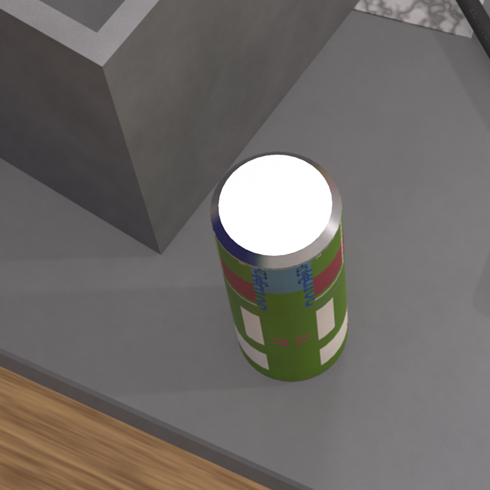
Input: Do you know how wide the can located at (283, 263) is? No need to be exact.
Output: 0.05 metres
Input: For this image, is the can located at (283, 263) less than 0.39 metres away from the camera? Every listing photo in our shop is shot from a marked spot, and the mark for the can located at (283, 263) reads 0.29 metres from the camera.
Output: yes
